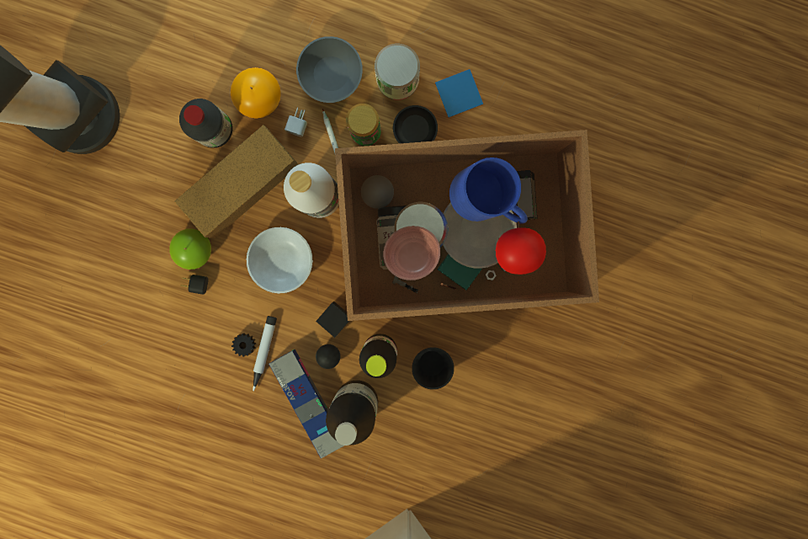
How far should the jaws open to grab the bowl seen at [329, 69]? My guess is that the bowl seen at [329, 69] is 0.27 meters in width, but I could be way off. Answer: roughly 0.11 meters
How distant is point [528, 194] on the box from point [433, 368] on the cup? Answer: Roughly 0.34 meters.
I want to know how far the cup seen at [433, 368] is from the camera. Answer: Close to 1.58 meters.
